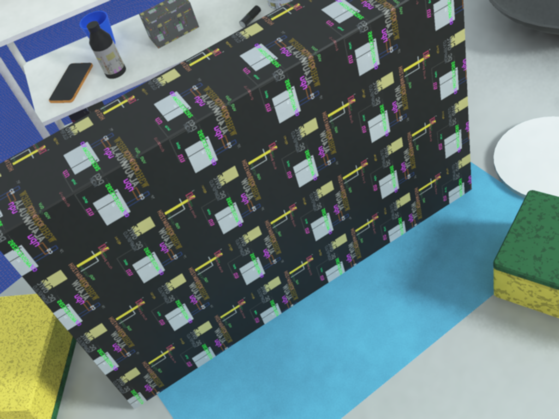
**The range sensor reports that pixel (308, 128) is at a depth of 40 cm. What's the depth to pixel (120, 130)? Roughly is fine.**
37 cm

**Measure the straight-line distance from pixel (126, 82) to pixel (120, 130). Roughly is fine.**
143 cm

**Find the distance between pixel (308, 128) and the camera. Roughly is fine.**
40 cm

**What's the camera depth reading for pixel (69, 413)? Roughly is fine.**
48 cm

